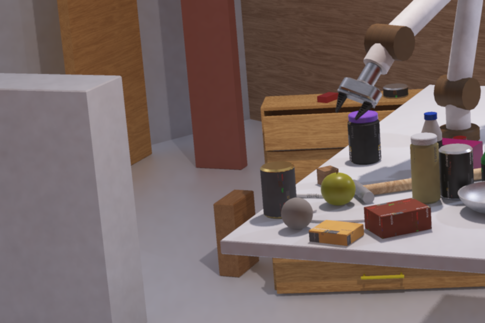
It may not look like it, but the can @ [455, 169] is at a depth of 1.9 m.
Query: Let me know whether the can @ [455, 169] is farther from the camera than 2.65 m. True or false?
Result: False
